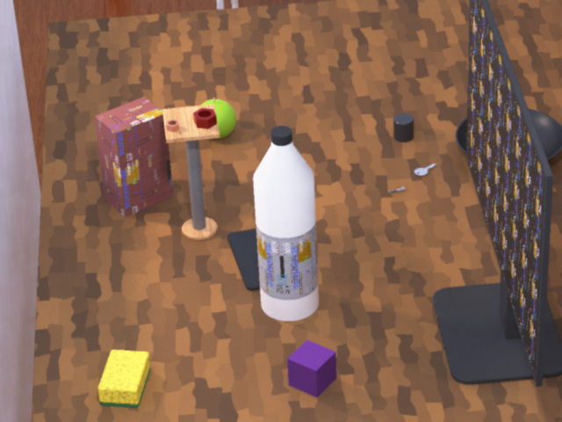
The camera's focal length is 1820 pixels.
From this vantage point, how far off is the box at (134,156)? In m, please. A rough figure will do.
2.9
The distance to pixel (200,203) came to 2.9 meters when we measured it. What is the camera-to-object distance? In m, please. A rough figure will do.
2.9
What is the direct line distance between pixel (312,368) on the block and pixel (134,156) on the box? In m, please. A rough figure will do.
0.5
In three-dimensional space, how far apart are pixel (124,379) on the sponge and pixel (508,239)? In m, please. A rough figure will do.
0.6
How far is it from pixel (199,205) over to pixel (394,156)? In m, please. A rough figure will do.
0.4
